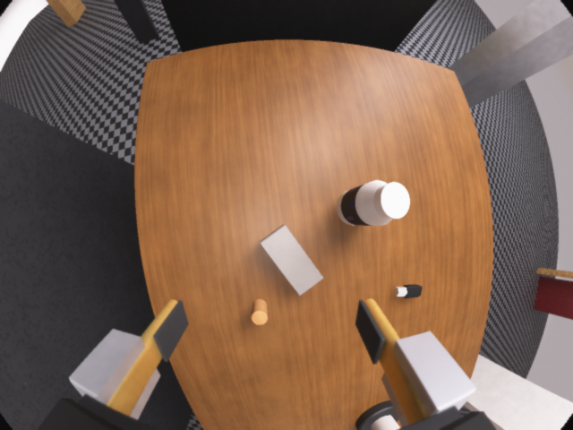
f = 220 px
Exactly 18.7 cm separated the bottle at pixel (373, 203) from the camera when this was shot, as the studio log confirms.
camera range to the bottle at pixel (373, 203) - 18.7 cm.
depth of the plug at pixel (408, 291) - 26.5 cm.
